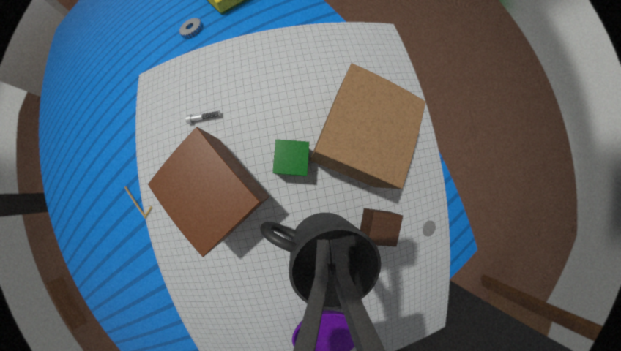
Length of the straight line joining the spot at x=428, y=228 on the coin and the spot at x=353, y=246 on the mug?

About 118 millimetres.

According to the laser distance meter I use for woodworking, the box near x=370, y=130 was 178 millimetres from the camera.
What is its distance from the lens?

178 millimetres.

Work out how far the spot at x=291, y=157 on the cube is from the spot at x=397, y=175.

About 107 millimetres.

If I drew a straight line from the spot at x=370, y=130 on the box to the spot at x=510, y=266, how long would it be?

About 2494 millimetres.

